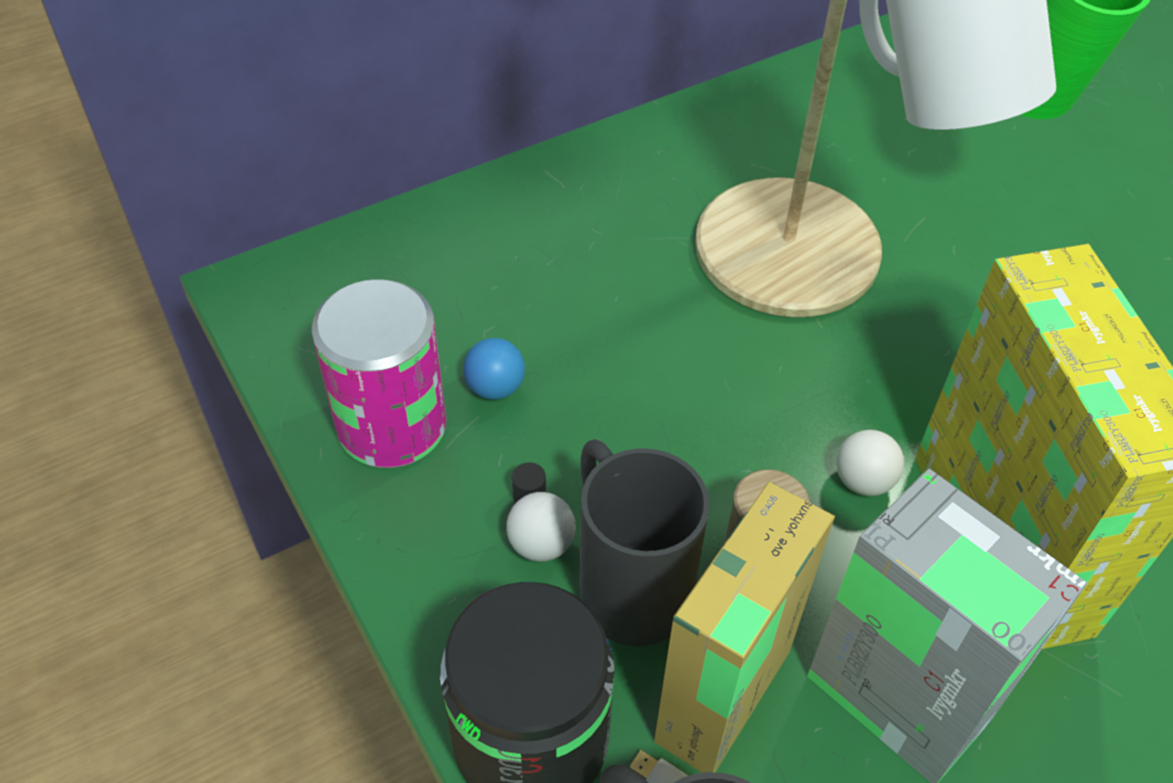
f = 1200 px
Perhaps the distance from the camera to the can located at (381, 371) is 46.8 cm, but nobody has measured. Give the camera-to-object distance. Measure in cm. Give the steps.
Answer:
Real size: about 7.1 cm
Endpoints: (325, 387), (438, 359)
Size in the image = sqrt((438 - 325)^2 + (387 - 359)^2) = 116 px
Depth = focal length * real size / size in the image = 1200 * 7.1 / 116 = 73.4 cm
